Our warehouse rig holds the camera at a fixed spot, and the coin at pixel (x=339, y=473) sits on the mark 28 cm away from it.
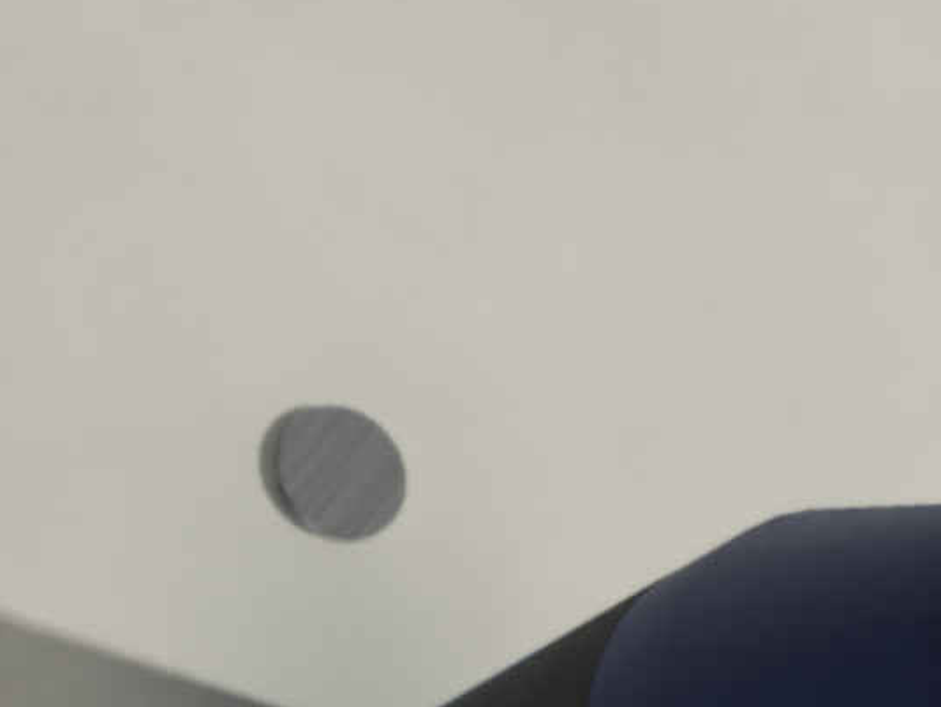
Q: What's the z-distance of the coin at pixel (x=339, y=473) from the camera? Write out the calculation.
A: Depth = 28.0 cm, as given
There's nothing to calculate: the depth is 28.0 cm.
